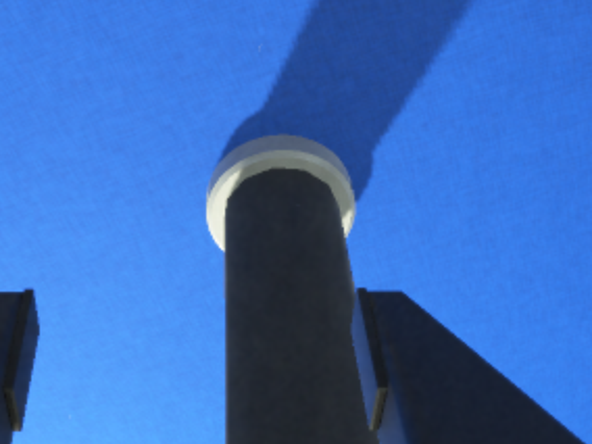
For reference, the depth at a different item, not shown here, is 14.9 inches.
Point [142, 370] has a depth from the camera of 25.3 inches.
